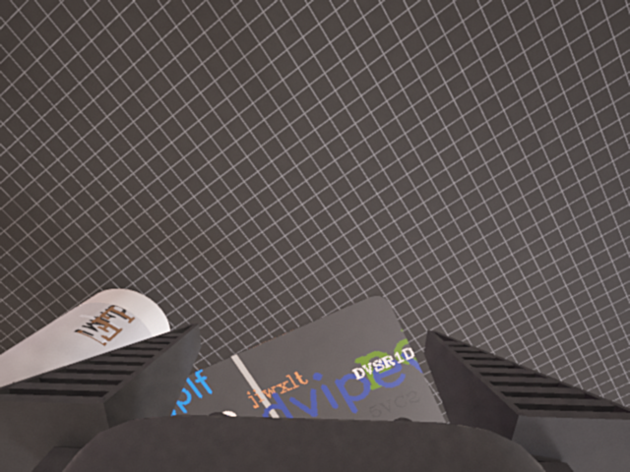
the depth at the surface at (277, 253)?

14.8 cm

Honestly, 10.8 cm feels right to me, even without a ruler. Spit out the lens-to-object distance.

14.8 cm

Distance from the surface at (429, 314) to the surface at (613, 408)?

9.6 cm

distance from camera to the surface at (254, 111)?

12.8 cm

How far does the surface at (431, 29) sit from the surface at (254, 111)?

8.4 cm

